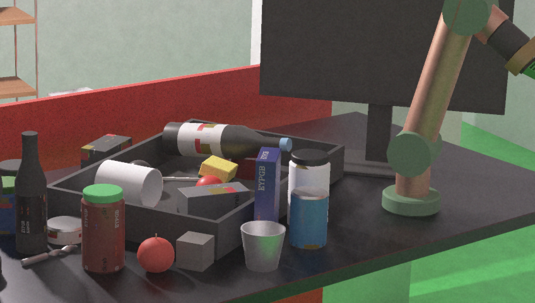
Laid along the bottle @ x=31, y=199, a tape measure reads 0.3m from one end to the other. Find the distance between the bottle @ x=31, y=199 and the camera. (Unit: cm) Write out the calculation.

Real size ≈ 30.0 cm (as stated)
Opposite edges: (29, 131), (32, 253)
Apparent size = √((32 - 29)² + (253 - 131)²) = 122 px
Focal length ≈ 1340 px
Distance = focal length × real size / apparent size = 1340 × 30.0 / 122 = 329.5 cm
